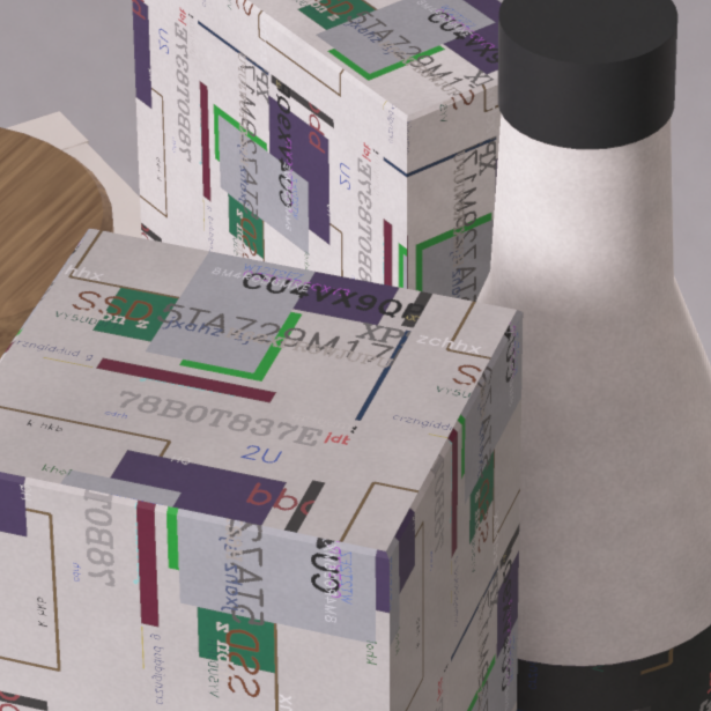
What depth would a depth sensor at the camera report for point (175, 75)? Roughly 94.7 cm.
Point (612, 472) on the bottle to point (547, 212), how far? They're about 5 cm apart.
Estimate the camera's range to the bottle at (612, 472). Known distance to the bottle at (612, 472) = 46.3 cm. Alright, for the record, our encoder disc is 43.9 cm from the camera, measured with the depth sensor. Using the given value, 46.3 cm.
